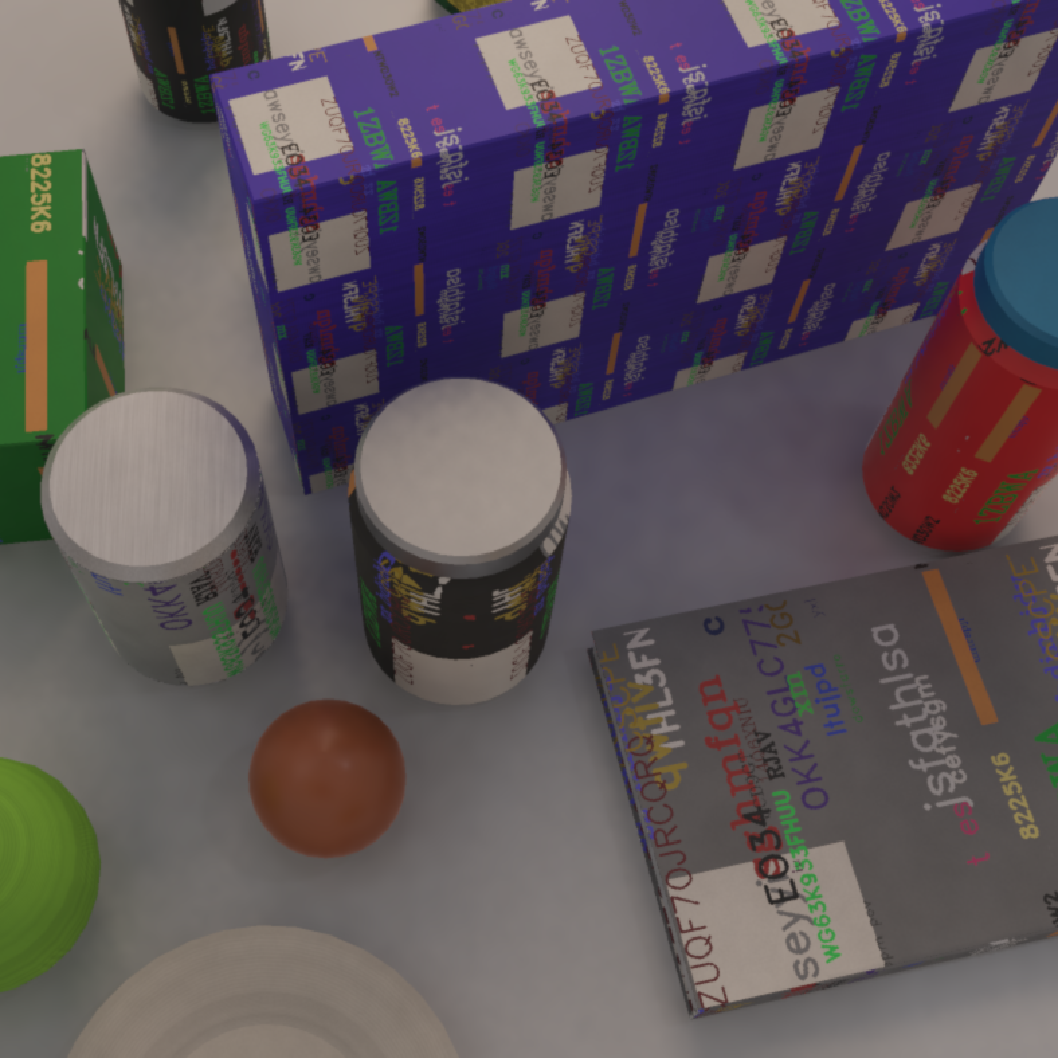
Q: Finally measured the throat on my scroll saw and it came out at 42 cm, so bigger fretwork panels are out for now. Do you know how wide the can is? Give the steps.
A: Depth ≈ 49.6 cm
Edge pixels: (78, 582), (264, 489)
Apparent size = sqrt((264 - 78)^2 + (582 - 489)^2) = 208 px
Focal length ≈ 1490 px
Physical size = depth * apparent size / focal length = 49.6 * 208 / 1490 = 6.9 cm
